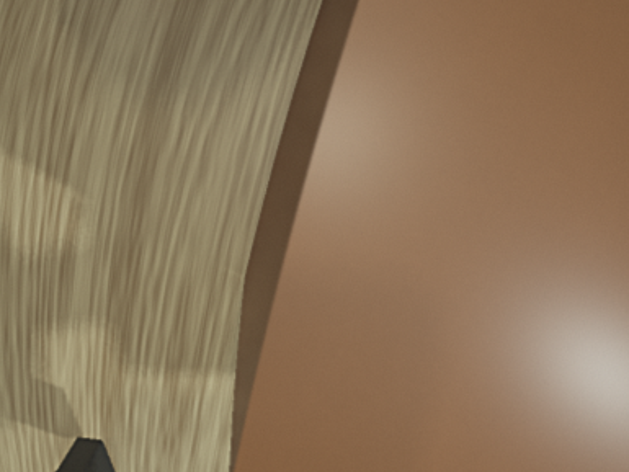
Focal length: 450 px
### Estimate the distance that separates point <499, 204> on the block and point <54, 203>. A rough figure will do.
approx. 11 cm

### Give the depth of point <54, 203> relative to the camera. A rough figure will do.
approx. 11 cm

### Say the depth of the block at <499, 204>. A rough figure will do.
approx. 4 cm

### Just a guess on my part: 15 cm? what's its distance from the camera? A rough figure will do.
approx. 4 cm

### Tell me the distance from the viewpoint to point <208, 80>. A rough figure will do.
approx. 11 cm

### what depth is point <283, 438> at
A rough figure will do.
approx. 4 cm

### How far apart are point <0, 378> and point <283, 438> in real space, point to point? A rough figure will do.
approx. 13 cm

